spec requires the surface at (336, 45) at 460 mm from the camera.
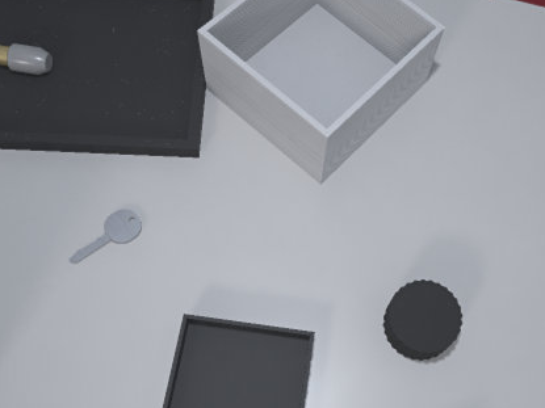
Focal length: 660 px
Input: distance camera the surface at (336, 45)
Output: 545 mm
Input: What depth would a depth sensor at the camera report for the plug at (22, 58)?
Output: 516 mm
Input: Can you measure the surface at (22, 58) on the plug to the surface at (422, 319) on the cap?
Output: 347 mm
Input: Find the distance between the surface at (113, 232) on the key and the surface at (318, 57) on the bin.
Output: 213 mm
